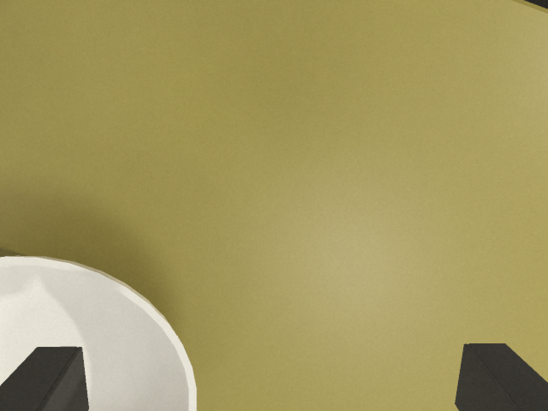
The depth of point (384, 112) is 18.4 centimetres.
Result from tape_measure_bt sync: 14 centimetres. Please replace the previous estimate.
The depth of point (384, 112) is 14 centimetres.
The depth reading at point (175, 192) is 14.3 centimetres.
